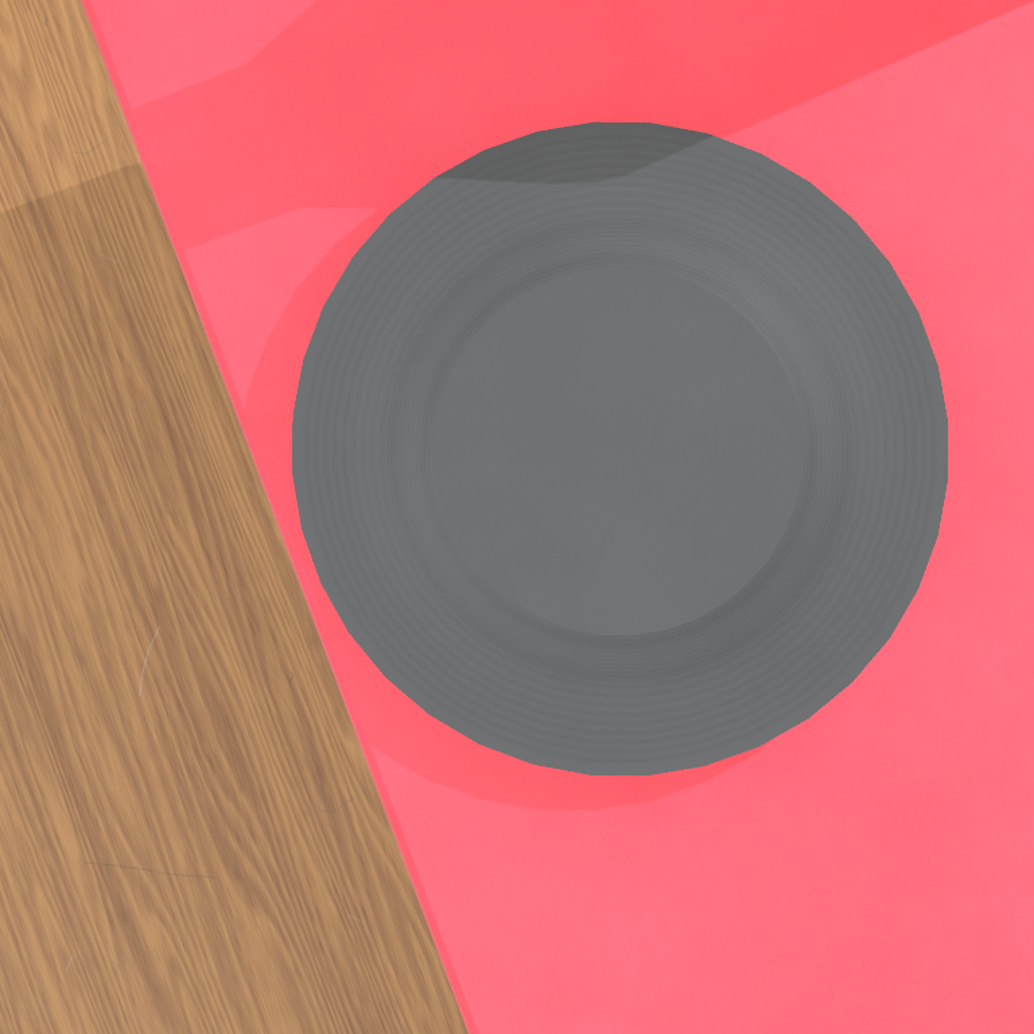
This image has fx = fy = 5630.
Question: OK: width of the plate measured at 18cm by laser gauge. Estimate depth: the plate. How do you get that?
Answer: Physical span ≈ 18.0 cm, as given
Edge pixels: (292, 449), (947, 449)
Span in pixels = 947 - 292 = 655 px
Depth = focal length · physical span / span in pixels = 5630 · 18.0 / 655 = 154.7 cm
